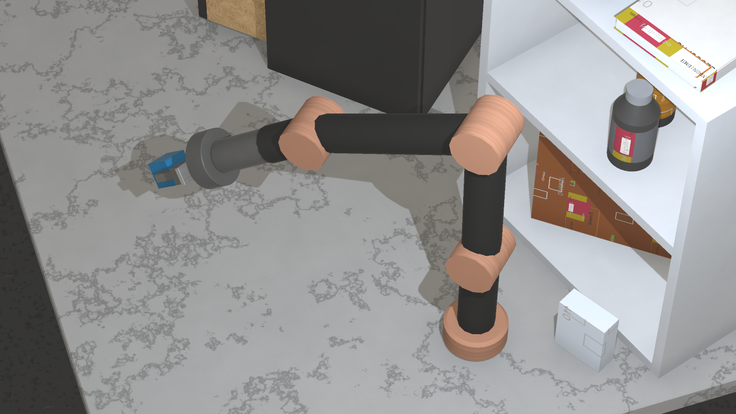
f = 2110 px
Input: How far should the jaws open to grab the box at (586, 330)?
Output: It's about 0.3 feet across.
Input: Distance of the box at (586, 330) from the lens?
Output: Estimated at 8.2 feet.
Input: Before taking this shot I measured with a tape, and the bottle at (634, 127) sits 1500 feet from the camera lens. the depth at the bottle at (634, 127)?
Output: It looks closer to 7.8 feet, so I'd double-check that 1500 feet.
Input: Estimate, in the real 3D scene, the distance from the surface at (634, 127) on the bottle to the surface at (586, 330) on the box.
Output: Somewhere around 0.9 feet.
